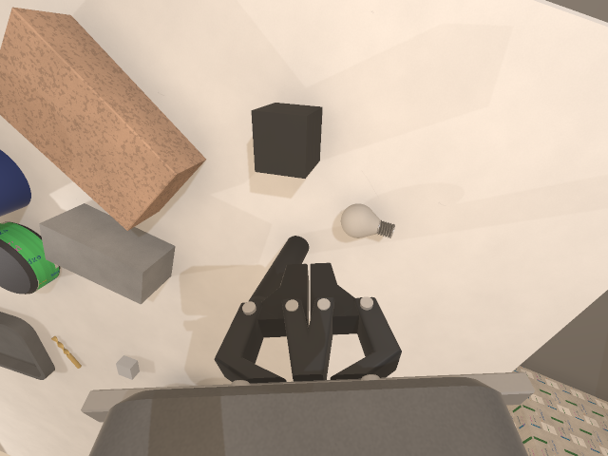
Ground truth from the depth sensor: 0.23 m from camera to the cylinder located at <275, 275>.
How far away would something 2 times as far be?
0.46 m

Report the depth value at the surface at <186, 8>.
0.215 m

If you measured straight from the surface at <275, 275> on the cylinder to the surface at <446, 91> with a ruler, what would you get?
0.176 m

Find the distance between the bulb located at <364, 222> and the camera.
0.227 m

